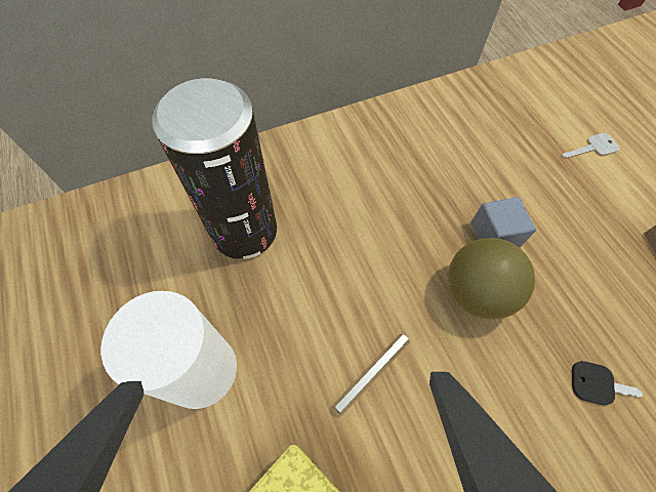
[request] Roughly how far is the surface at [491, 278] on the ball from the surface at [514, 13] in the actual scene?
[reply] 1.779 meters
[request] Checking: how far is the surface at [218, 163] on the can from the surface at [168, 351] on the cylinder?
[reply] 0.099 meters
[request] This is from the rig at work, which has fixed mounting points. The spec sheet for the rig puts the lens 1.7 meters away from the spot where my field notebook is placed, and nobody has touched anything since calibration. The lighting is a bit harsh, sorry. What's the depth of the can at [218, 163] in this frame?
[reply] 0.214 meters
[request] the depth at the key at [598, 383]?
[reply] 0.276 meters
